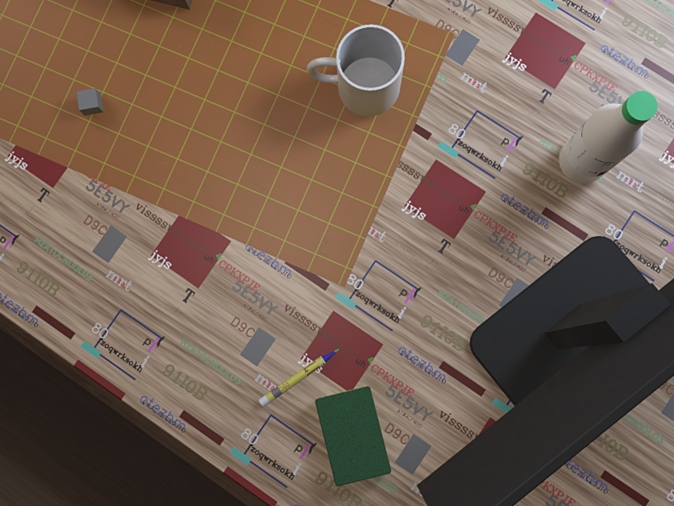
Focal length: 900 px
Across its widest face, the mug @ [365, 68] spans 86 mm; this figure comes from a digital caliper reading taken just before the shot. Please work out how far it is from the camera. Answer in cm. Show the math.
True size = 8.6 cm (given)
Edge pixels: (339, 44), (398, 94)
Size in the image = √((398 − 339)² + (94 − 44)²) = 77 px
Depth = focal length × true size / size in the image = 900 × 8.6 / 77 = 100.5 cm
